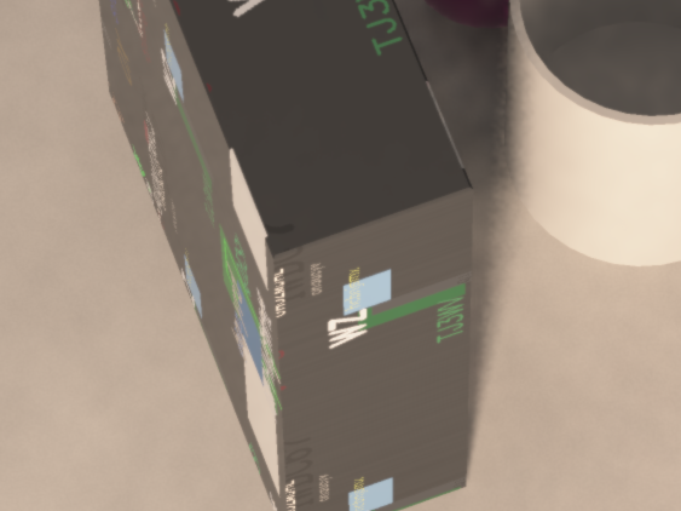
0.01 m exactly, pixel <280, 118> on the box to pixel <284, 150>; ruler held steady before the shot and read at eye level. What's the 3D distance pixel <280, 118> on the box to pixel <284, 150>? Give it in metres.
0.01 m
